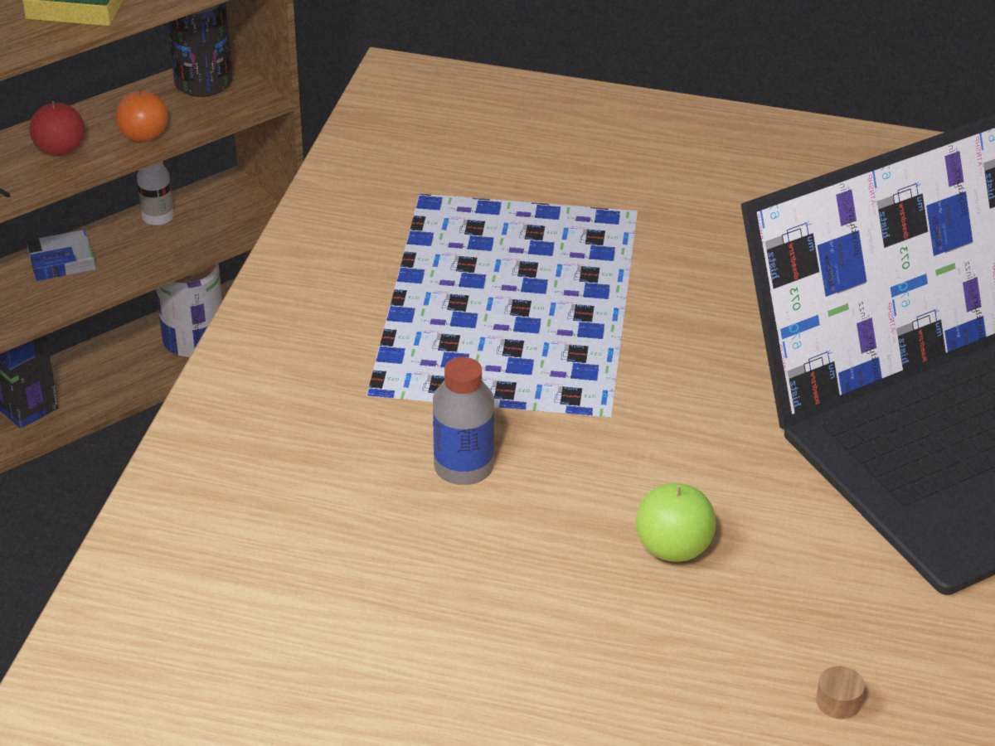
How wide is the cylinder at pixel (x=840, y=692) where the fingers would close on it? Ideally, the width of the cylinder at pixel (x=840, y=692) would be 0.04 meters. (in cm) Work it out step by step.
Depth ≈ 154.9 cm
Opposite edges: (818, 688), (862, 696)
Span in pixels = sqrt((862 - 818)^2 + (696 - 688)^2) = 45 px
Focal length ≈ 2130 px
Real span = depth * span in pixels / focal length = 154.9 * 45 / 2130 = 3.3 cm
